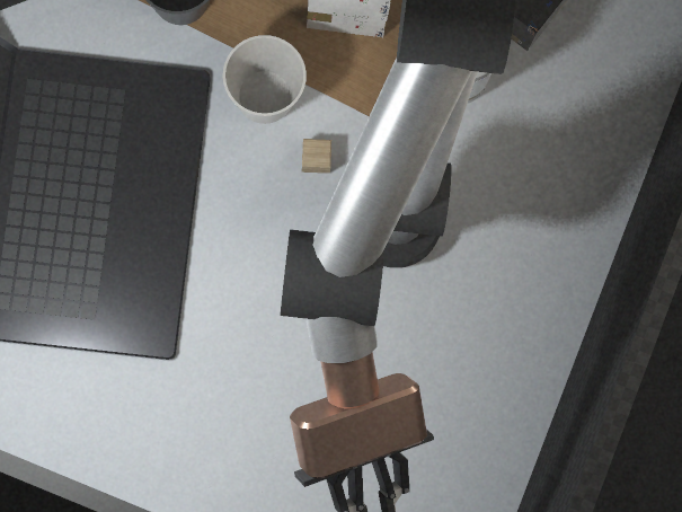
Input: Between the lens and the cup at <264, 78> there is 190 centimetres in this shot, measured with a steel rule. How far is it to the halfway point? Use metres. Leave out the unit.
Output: 0.95
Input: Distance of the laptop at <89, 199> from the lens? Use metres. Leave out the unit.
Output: 1.86
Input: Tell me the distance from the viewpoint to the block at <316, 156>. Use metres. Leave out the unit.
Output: 1.86
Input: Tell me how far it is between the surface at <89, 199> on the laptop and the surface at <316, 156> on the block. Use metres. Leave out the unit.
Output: 0.25
